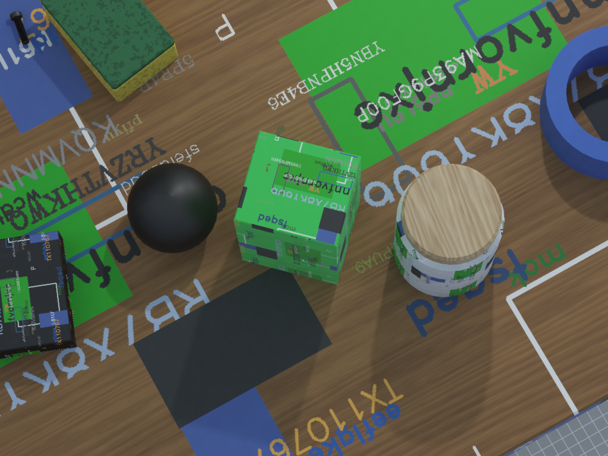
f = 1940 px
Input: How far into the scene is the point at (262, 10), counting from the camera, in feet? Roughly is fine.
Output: 5 ft.
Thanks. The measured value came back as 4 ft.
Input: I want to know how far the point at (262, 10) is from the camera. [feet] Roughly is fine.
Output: 4 ft from the camera.
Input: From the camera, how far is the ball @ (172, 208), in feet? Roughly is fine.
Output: The depth is 4 ft.
